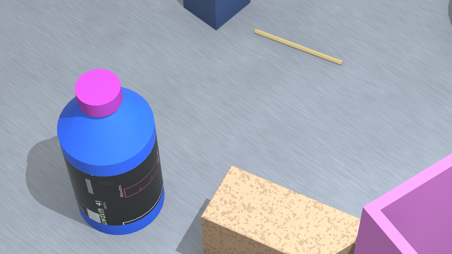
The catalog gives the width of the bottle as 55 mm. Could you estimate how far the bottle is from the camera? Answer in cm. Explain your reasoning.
True size = 5.5 cm (given)
Opposite edges: (64, 158), (157, 144)
Size in pixels = √((157 − 64)² + (158 − 144)²) = 94 px
Focal length ≈ 970 px
Depth = focal length × true size / size in pixels = 970 × 5.5 / 94 = 56.8 cm
